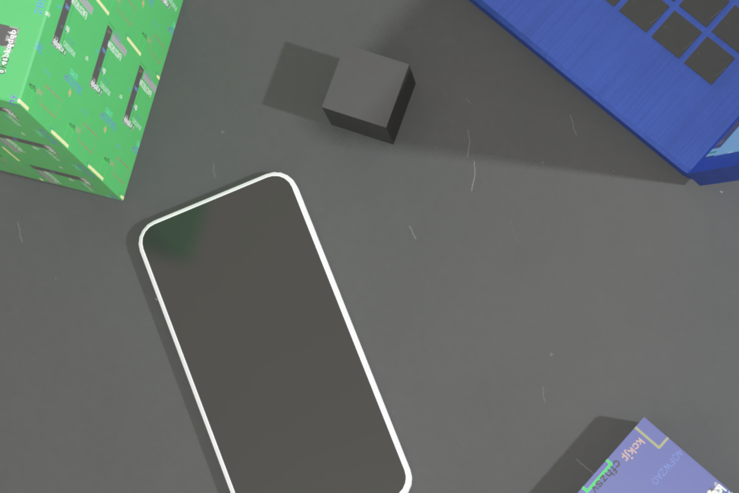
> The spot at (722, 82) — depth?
Around 91.2 cm.
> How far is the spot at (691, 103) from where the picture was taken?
Around 91.2 cm.
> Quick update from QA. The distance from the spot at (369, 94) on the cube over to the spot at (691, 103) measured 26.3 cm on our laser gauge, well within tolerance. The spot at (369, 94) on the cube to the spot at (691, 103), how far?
26.3 cm.
